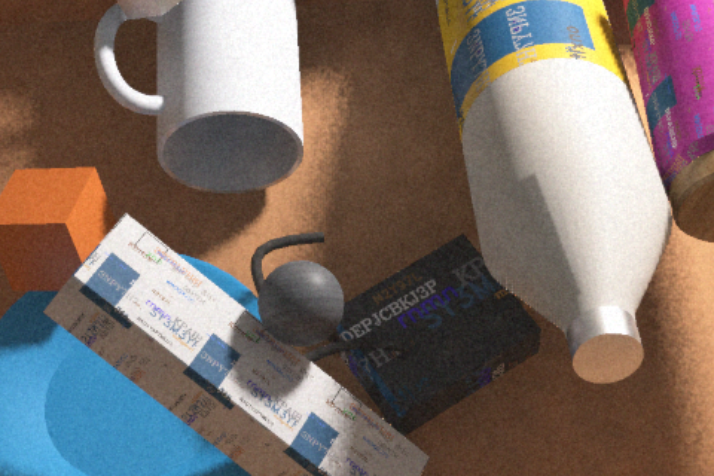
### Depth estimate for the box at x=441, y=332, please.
77.1cm

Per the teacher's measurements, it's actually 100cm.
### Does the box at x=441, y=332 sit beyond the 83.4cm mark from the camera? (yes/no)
yes

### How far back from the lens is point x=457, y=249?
103.2cm

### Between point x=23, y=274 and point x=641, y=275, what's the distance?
41.5cm

